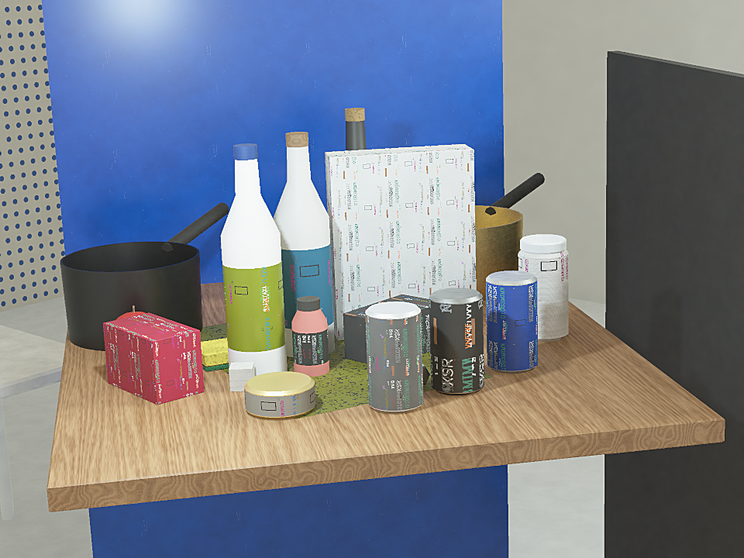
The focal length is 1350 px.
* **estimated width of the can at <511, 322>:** 0.06 metres.
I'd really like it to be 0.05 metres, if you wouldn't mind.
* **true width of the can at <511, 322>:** 0.06 metres.
